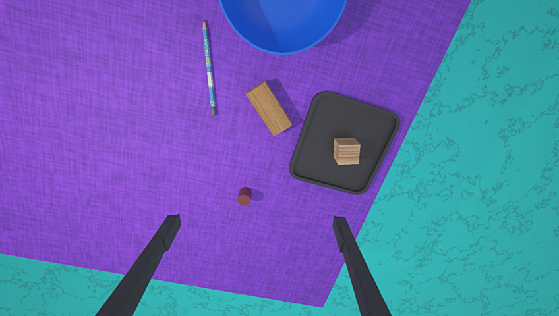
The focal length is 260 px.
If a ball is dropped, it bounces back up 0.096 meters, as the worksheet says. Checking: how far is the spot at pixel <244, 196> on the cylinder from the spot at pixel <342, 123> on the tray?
0.221 meters.
